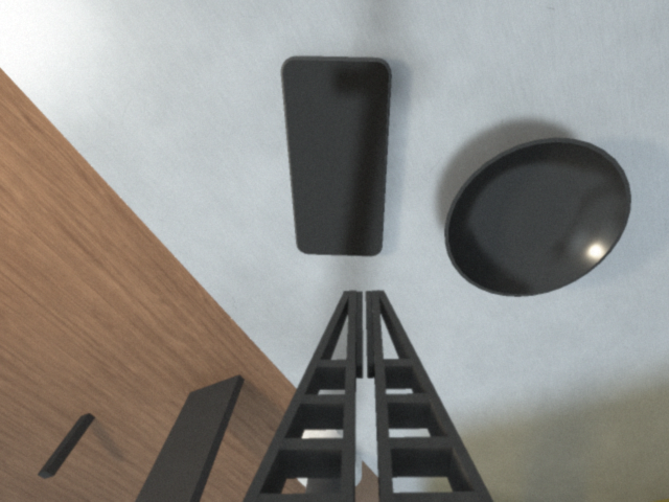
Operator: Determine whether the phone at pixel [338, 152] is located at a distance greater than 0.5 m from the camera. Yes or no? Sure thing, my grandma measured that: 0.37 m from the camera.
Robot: No.
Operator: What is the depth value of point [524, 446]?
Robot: Approx. 0.617 m.
